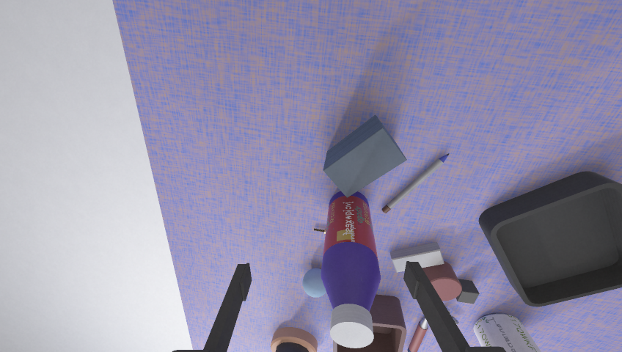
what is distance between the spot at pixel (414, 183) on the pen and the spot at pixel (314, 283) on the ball 19.4 cm
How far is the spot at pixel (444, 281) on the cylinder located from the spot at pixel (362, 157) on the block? 21.3 cm
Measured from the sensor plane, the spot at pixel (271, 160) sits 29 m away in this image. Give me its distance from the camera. Roughly 28.9 cm. The 29 m figure must have the wrong number or unit.
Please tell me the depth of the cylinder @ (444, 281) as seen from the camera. 29.6 cm
